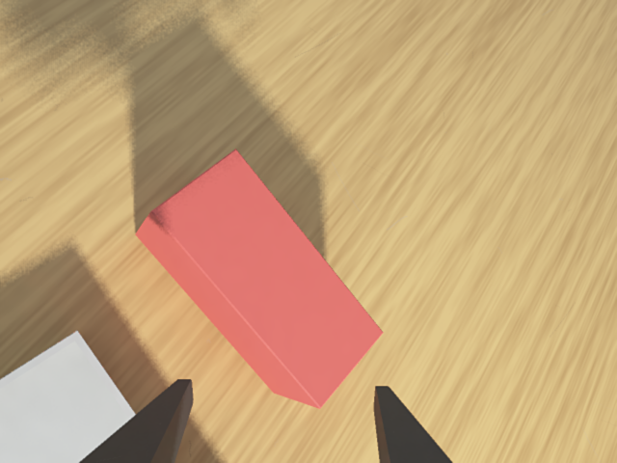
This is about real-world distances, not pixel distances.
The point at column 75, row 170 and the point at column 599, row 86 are 44.5 cm apart.
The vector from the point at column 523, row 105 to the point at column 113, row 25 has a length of 30.9 cm.
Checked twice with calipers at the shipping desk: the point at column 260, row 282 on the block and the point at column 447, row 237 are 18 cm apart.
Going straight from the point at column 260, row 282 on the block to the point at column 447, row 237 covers 18 cm.
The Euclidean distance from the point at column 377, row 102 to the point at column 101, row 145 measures 18.6 cm.
